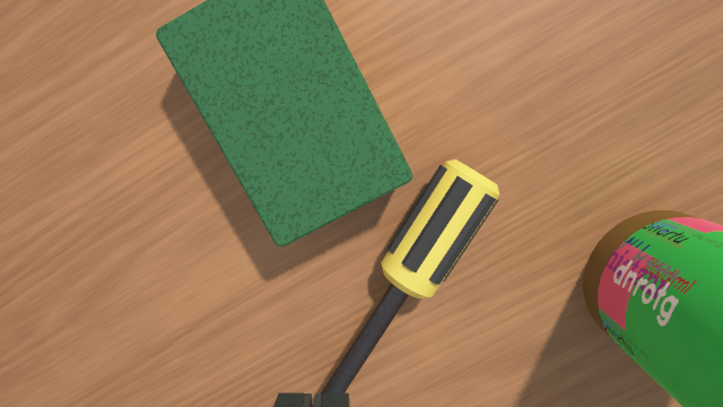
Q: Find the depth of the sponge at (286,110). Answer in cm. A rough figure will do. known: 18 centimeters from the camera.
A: 18
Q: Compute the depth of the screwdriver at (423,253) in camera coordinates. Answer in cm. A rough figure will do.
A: 20
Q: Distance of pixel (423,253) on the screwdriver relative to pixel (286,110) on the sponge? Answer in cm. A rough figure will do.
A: 8
